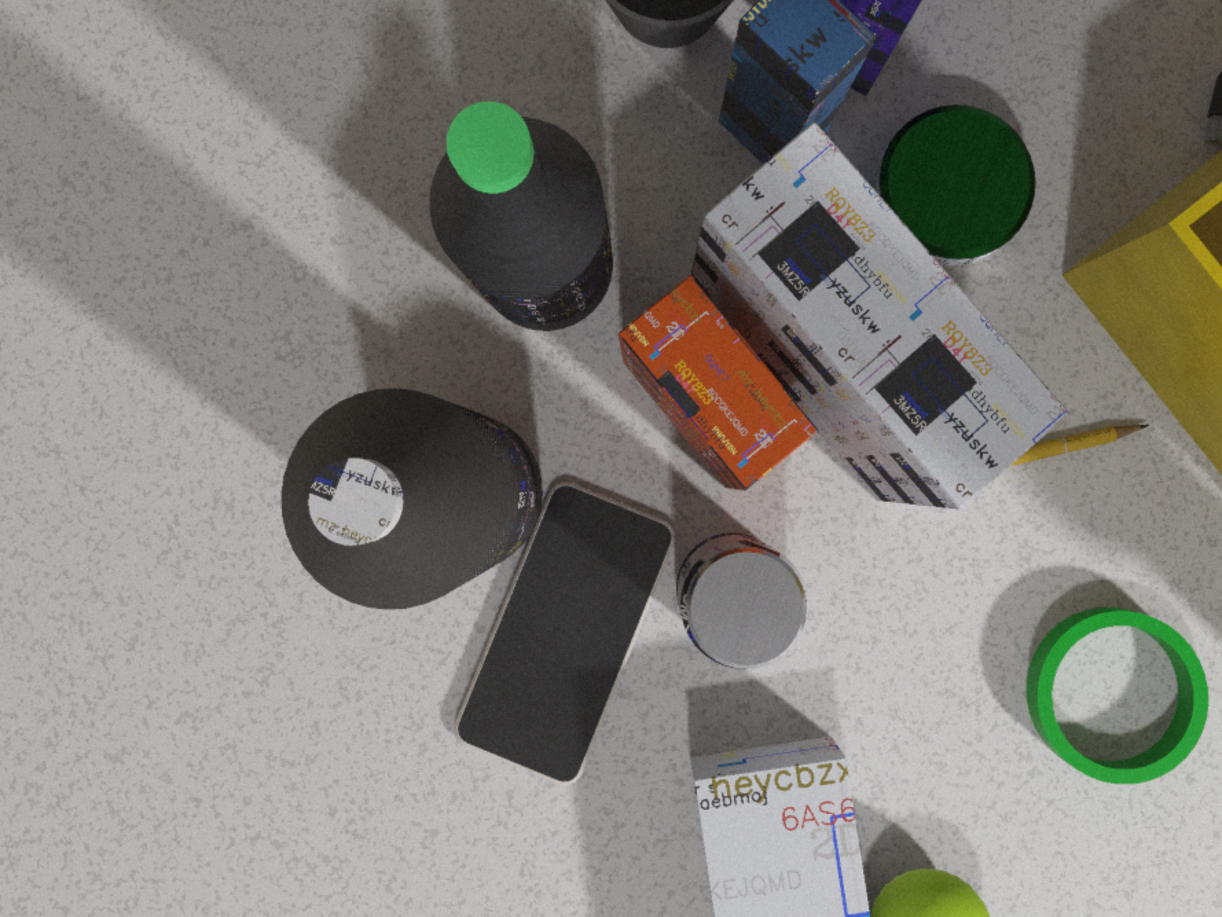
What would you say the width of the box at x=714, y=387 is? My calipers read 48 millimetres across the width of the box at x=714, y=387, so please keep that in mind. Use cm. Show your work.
Physical size = 4.8 cm (as stated)
No estimate is needed, so the answer is 4.8 cm.
